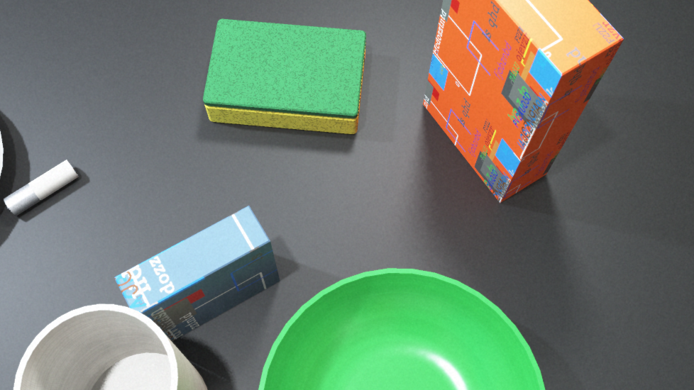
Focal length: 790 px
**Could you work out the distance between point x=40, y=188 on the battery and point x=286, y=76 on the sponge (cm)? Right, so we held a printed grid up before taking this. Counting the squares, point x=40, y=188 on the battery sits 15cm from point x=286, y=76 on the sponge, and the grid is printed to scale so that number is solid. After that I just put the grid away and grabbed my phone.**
Straight line: 15 cm.

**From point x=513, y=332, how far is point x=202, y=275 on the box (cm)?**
15.2 cm

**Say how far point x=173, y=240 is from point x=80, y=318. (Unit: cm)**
10.8 cm

